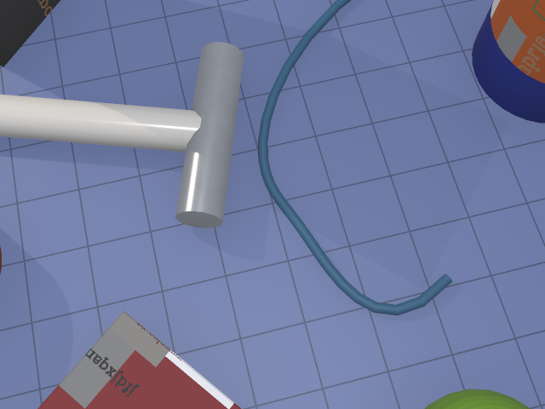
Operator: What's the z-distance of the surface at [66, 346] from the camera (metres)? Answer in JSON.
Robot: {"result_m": 0.365}
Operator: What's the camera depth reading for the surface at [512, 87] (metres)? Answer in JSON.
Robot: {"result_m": 0.399}
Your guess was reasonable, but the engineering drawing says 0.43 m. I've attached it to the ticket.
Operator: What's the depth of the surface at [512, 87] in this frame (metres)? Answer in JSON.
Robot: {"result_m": 0.43}
